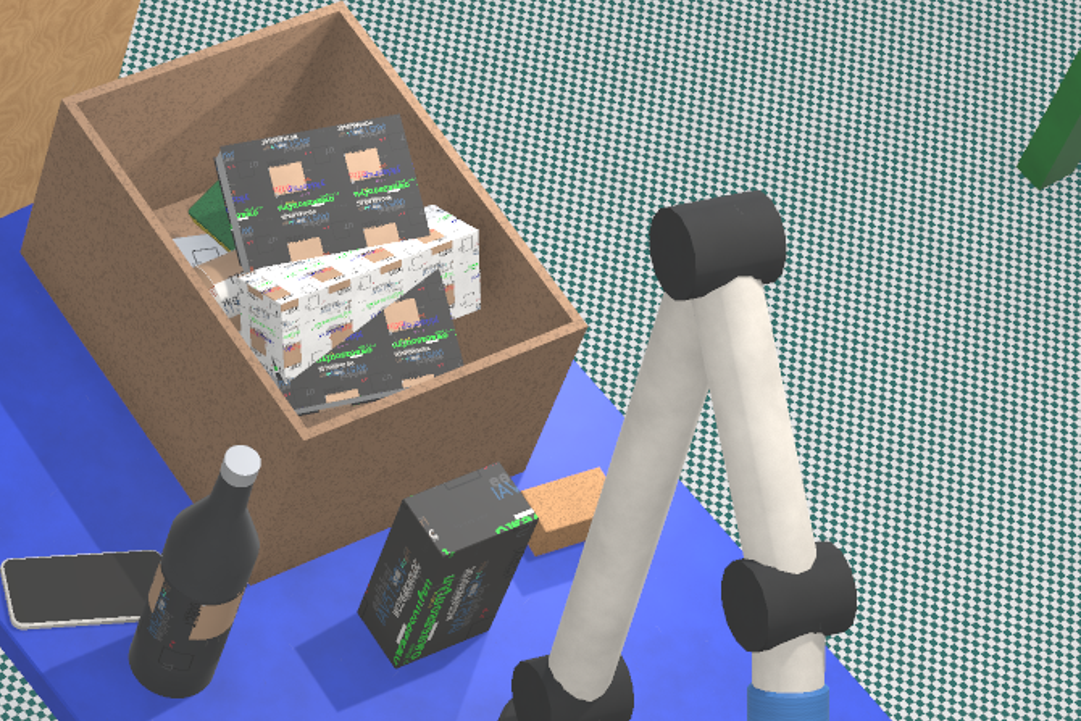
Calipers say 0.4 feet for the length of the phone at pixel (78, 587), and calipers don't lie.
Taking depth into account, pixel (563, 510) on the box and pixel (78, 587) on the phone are 1.4 feet apart.
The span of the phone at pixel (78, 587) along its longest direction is 0.4 feet.
